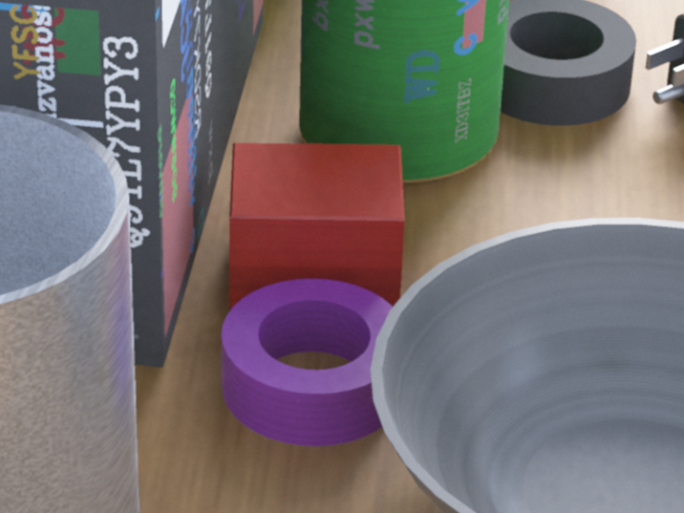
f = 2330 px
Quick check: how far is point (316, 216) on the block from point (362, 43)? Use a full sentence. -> Measured in 3D, the distance from point (316, 216) on the block to point (362, 43) is 2.8 inches.
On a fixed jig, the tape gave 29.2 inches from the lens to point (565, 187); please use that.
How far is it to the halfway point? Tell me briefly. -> It works out to 14.6 inches.
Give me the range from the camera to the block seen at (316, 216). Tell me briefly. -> The depth of the block seen at (316, 216) is 26.1 inches.
